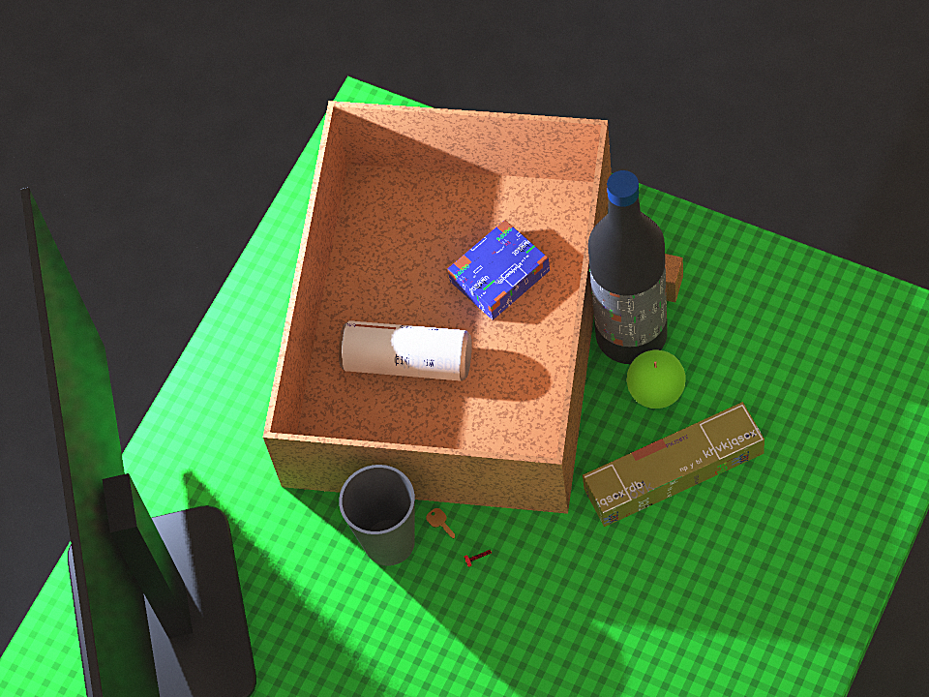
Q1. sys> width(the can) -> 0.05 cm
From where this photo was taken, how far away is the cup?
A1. ~2.46 meters

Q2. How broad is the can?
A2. About 0.05 meters, going by the photo. Is 0.05 cm a typo?

